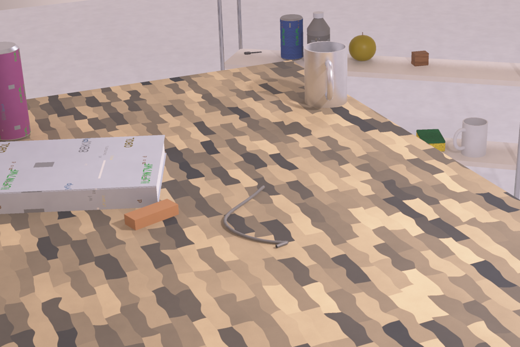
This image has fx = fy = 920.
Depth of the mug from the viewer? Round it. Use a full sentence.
The mug has a depth from the camera of 138 cm.

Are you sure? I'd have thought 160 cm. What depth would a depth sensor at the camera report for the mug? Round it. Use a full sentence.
The z-distance from the camera to the mug is 138 cm.

